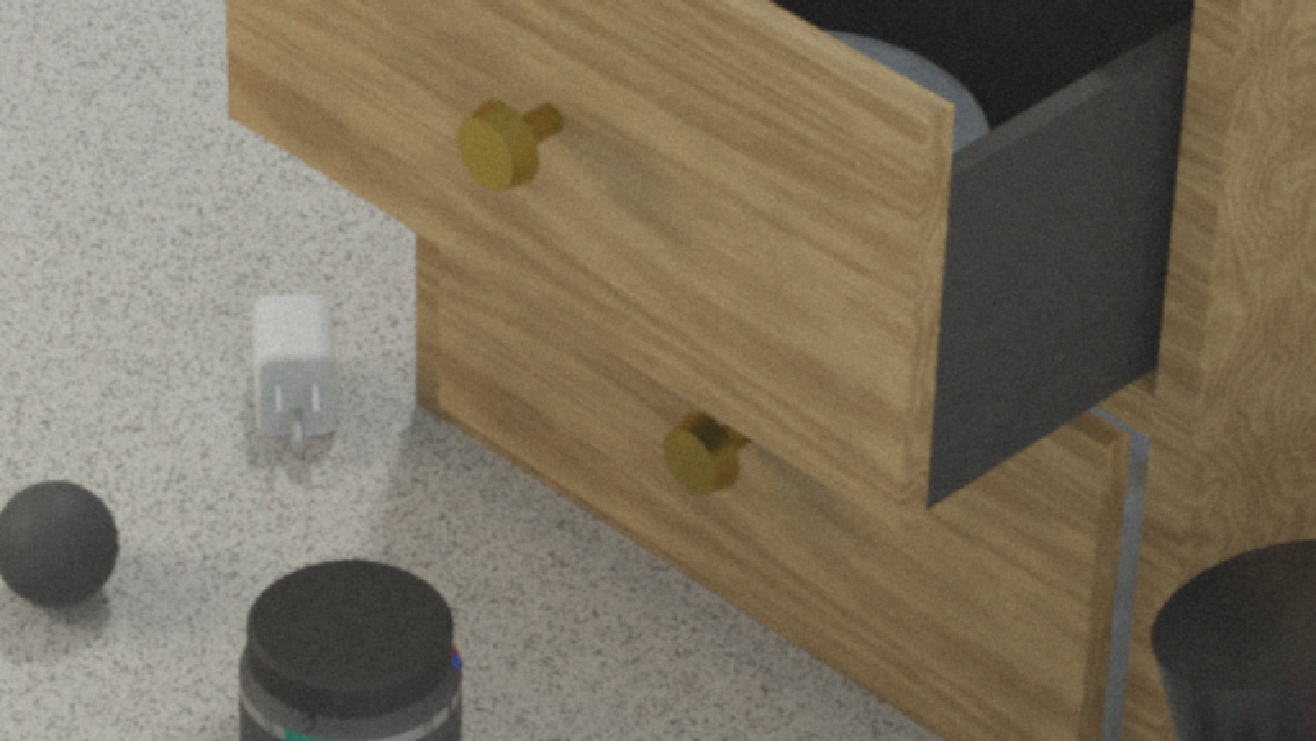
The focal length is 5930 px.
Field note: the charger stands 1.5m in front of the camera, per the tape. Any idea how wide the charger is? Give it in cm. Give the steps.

Depth = 150.0 cm (as stated)
Endpoints: (254, 371), (335, 371)
Span in pixels = 335 - 254 = 81 px
Actual span = depth * span in pixels / focal length = 150.0 * 81 / 5930 = 2.0 cm
